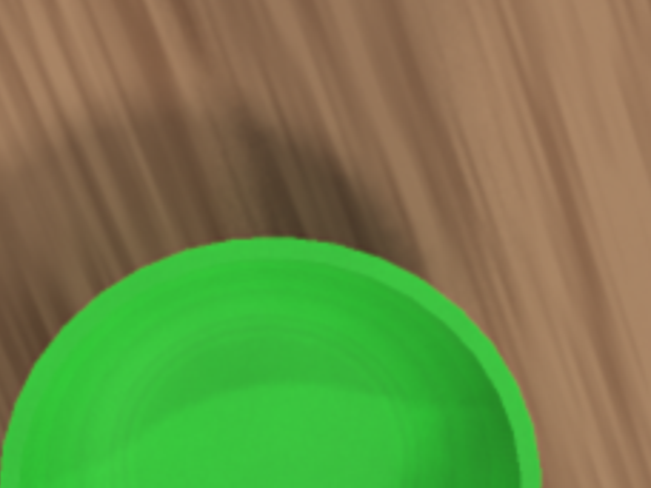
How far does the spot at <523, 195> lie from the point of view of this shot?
24.5 centimetres
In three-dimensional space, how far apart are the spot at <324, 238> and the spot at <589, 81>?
4.7 centimetres
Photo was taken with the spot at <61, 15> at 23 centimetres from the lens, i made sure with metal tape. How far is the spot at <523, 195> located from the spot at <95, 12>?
7.2 centimetres
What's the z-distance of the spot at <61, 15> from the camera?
23 centimetres
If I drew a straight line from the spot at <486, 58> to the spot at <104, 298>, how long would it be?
6.9 centimetres
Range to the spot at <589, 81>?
23.8 centimetres
